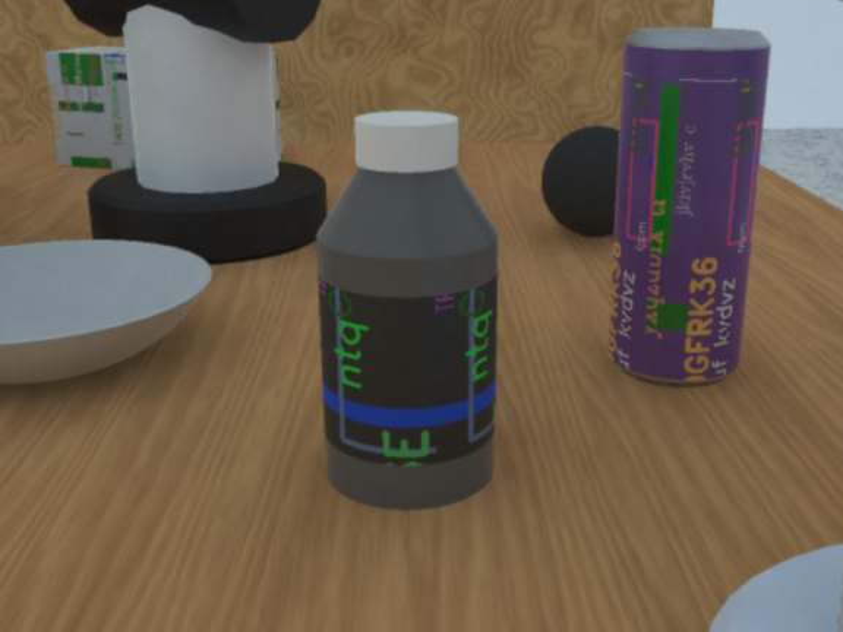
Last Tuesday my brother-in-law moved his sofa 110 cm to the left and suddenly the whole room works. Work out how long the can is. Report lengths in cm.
It's about 13.4 cm long.
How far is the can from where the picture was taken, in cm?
The can sits about 35.5 cm away.
